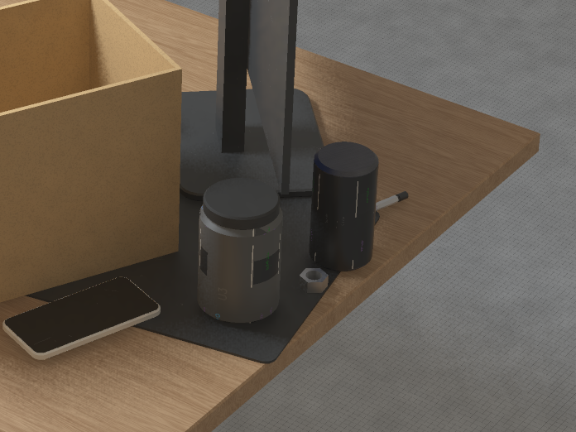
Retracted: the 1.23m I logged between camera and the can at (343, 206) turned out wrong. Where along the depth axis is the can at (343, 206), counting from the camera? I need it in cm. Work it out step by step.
Physical size: about 13.5 cm
Endpoints: (338, 271), (347, 141)
Size in pixels = sqrt((347 - 338)^2 + (271 - 141)^2) = 130 px
Focal length: about 2640 px
Depth = focal length * physical size / size in pixels = 2640 * 13.5 / 130 = 274.2 cm
